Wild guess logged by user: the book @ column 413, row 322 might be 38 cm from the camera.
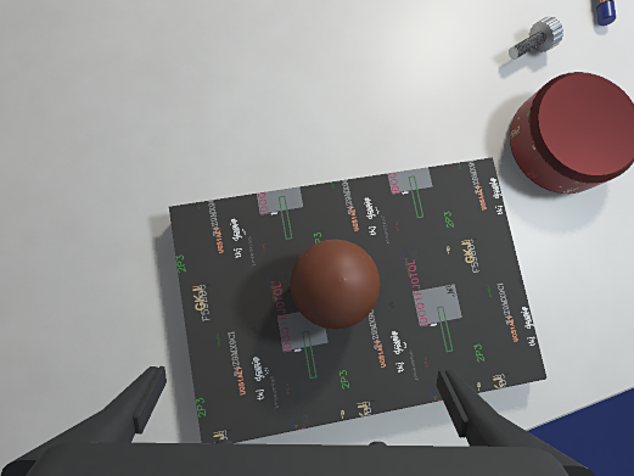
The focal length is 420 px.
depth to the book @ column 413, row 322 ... 28.8 cm.
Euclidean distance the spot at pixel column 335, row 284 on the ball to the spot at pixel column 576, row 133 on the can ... 21.4 cm.
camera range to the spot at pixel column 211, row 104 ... 32.5 cm.
